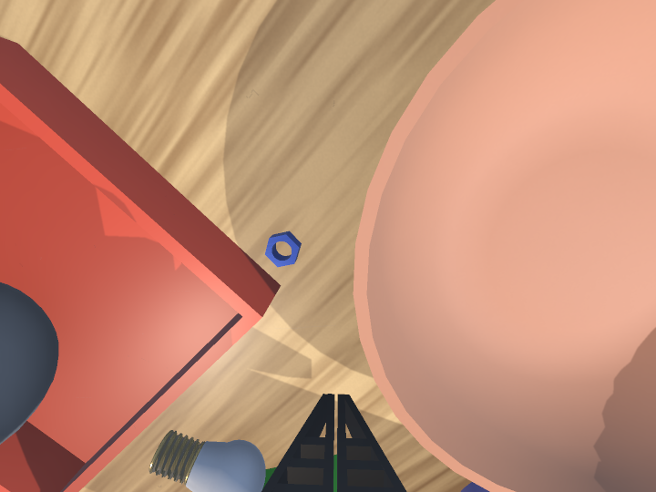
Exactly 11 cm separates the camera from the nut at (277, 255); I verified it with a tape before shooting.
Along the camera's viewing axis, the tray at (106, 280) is 11.8 cm out.
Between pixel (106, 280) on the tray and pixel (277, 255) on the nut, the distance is 7 cm.
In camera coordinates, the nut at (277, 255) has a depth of 11 cm.
